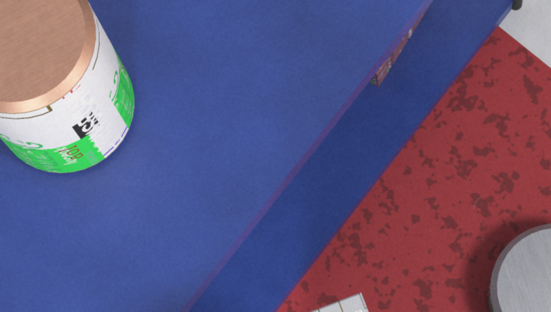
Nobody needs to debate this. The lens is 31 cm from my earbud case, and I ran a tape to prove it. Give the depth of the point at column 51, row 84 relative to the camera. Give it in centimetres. 71.6
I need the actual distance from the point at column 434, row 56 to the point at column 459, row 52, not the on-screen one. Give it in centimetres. 1.7
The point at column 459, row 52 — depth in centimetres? 102.7
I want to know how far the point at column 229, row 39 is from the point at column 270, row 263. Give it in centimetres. 21.3
